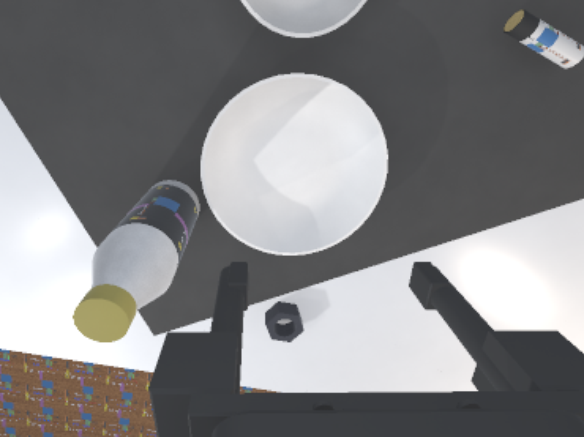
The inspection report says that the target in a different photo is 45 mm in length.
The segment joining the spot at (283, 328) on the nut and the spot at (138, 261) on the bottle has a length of 237 mm.
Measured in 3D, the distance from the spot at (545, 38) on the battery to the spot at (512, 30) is 27 mm.
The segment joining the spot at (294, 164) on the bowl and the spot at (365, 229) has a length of 105 mm.
